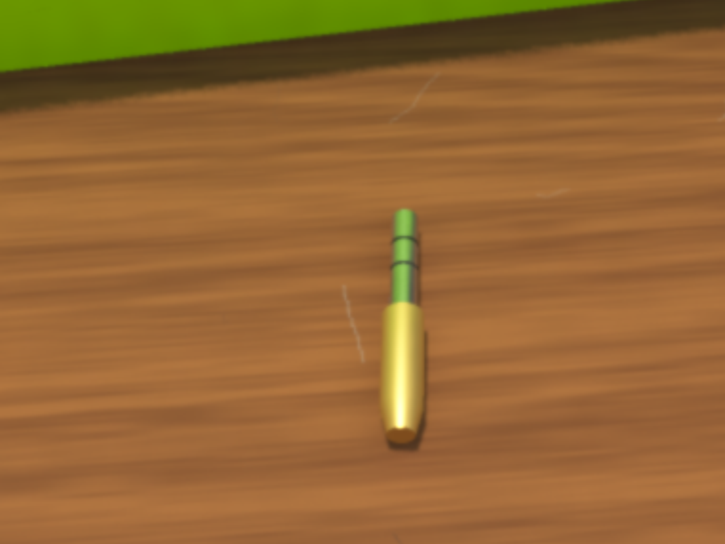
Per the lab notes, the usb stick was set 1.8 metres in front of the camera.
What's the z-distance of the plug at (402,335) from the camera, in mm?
Relative to the camera, the plug at (402,335) sits at a depth of 365 millimetres.
